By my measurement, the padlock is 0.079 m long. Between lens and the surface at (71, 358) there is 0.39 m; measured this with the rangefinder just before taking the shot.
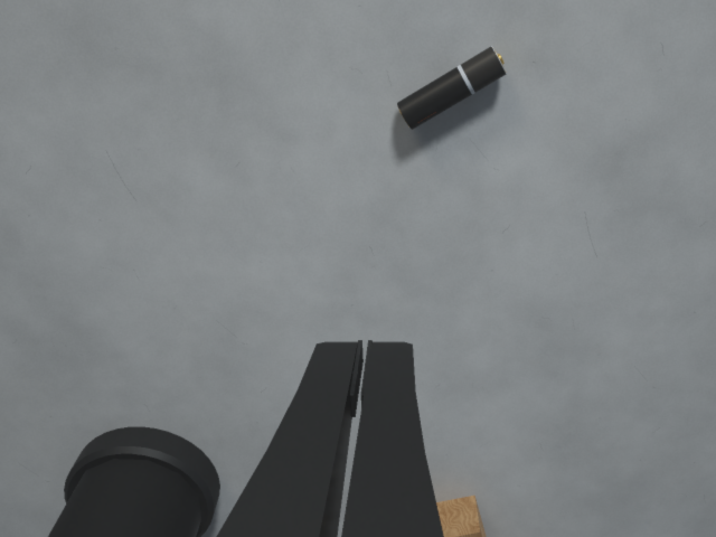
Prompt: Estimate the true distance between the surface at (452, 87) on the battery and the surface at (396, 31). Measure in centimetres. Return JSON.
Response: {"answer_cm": 3.6}

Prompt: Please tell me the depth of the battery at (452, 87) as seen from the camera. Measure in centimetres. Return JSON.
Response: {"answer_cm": 29.6}

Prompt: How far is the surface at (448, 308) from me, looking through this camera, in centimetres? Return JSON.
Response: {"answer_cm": 36.4}

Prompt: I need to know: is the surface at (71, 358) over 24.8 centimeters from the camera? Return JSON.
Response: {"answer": true}

